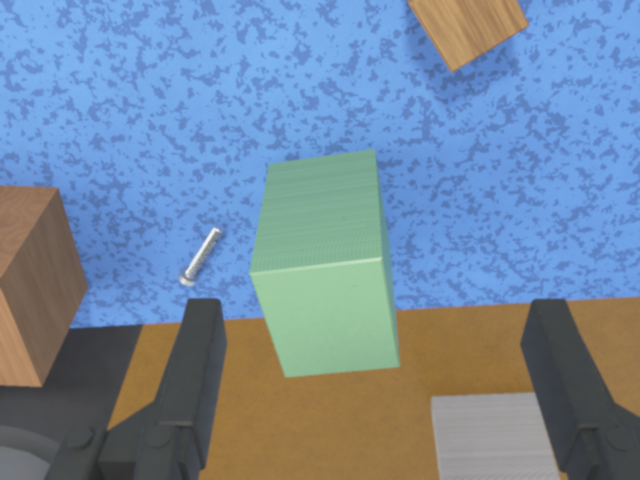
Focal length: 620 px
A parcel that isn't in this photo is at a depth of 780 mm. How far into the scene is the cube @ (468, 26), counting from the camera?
191 mm
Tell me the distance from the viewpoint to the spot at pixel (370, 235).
207 mm
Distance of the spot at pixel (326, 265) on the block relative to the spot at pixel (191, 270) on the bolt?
106 mm
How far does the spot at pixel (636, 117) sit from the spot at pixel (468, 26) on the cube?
91 mm
